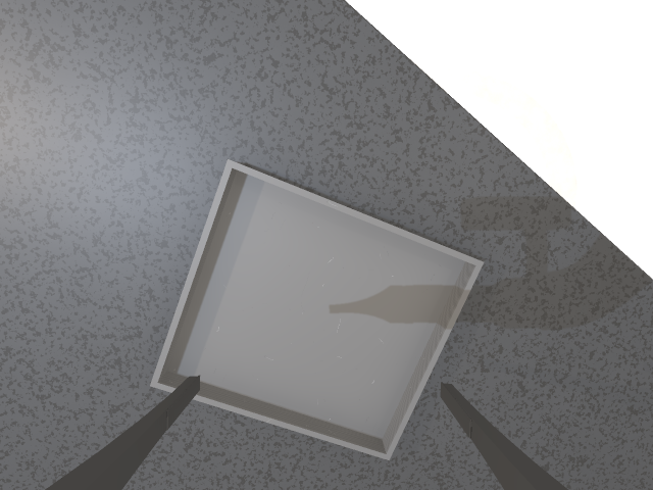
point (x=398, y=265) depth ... 26.6 cm
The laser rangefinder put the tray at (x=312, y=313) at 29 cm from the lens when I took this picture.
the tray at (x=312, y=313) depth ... 29 cm
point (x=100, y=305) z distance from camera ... 28.2 cm
